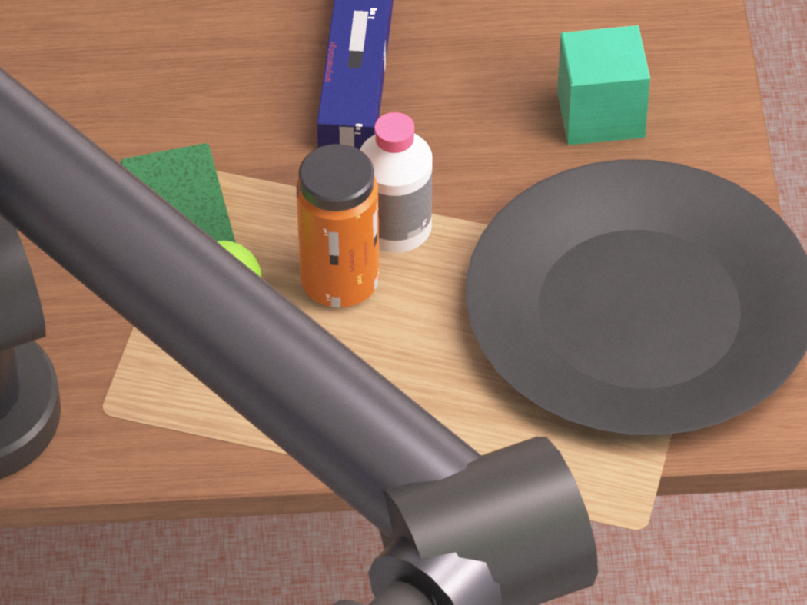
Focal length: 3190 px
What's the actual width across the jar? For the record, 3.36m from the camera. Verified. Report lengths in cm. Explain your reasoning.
Depth = 336.0 cm (from the question)
Edges: (297, 226), (377, 224)
Span in pixels = sqrt((377 - 297)^2 + (226 - 224)^2) = 80 px
True span = depth * span in pixels / focal length = 336.0 * 80 / 3190 = 8.4 cm
